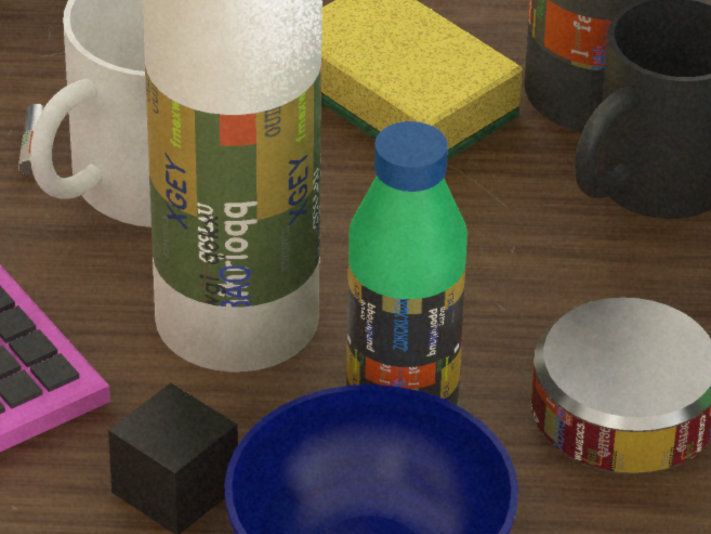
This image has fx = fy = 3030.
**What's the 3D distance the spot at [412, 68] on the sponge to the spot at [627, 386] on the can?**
The distance is about 0.24m.

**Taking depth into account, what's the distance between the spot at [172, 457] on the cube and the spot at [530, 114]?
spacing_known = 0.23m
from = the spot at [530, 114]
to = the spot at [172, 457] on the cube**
You said it's 0.23m.

